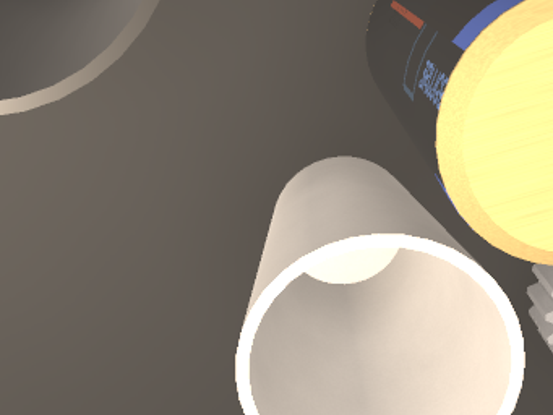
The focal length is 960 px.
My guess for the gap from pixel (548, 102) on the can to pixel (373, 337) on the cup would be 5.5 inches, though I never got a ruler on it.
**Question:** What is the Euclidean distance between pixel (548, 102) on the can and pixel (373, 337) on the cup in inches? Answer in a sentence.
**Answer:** I get 5.1 inches.

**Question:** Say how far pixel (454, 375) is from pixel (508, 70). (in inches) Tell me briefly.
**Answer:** Roughly 4 inches in a straight line.

